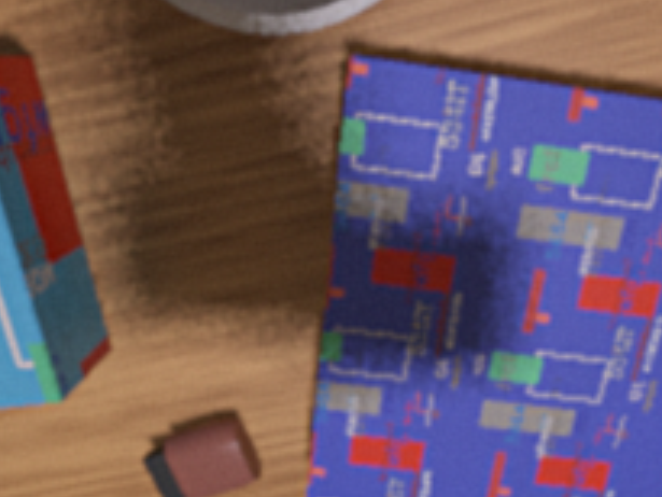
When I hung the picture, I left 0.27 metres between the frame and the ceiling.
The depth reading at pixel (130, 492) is 0.266 metres.
